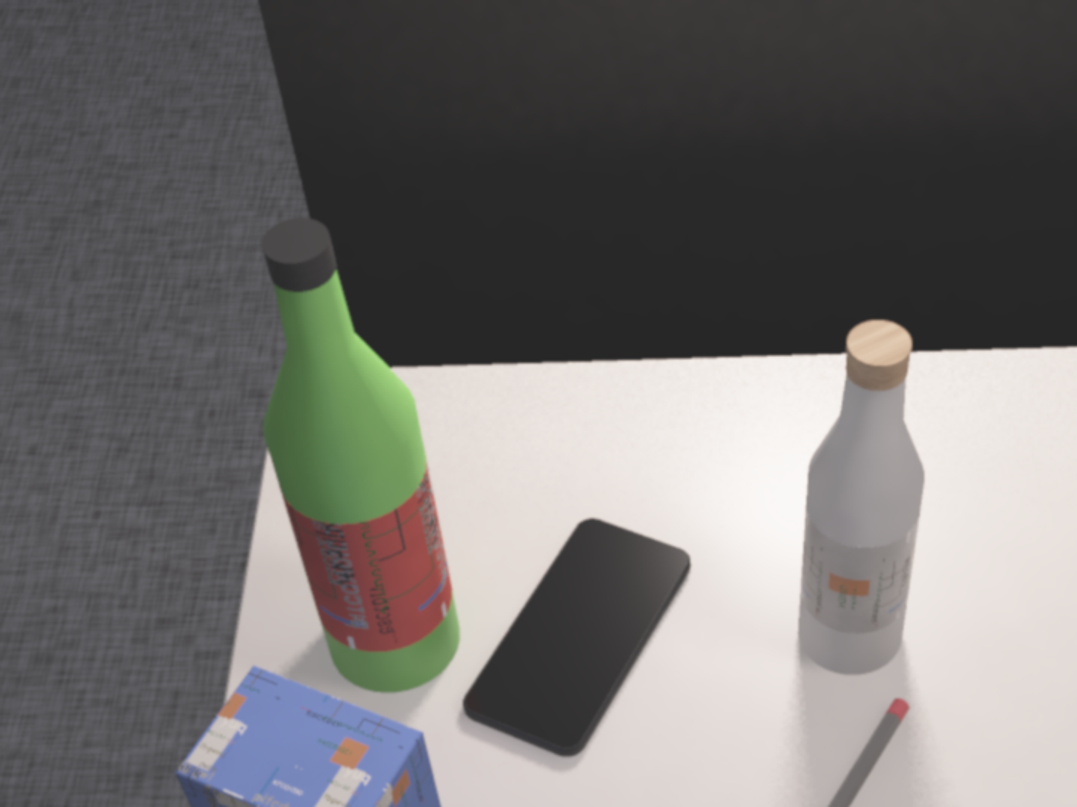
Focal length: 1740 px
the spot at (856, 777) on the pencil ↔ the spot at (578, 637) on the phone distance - 18 centimetres.
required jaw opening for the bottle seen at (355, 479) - 7 centimetres.
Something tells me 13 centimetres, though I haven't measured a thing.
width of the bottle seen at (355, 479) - 7 centimetres.
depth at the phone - 99 centimetres.
